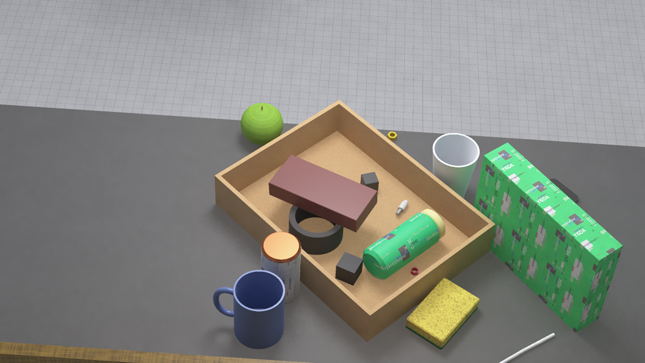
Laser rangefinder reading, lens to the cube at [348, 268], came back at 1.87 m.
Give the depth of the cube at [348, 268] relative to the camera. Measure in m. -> 1.87
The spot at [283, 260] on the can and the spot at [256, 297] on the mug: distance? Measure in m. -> 0.08
